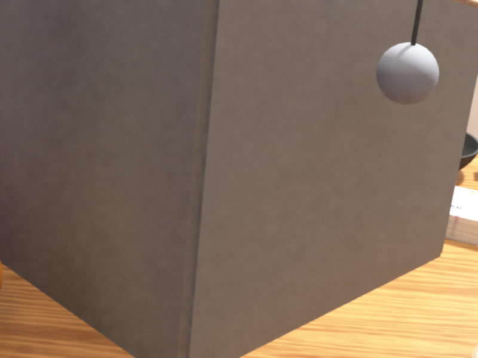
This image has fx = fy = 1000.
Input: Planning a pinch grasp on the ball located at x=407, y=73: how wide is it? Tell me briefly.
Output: Somewhere near 4 cm.
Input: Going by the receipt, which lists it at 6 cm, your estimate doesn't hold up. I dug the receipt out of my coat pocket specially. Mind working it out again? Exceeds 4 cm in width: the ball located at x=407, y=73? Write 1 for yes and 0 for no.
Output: 1
